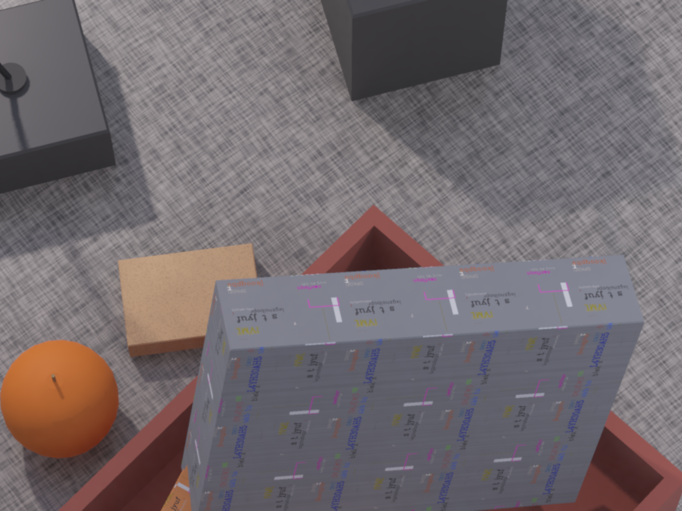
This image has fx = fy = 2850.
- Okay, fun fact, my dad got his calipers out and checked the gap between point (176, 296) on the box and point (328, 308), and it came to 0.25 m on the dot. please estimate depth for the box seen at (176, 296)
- about 1.68 m
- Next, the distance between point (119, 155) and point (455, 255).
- about 0.21 m
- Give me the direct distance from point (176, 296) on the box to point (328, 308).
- 0.25 m
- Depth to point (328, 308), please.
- about 1.44 m
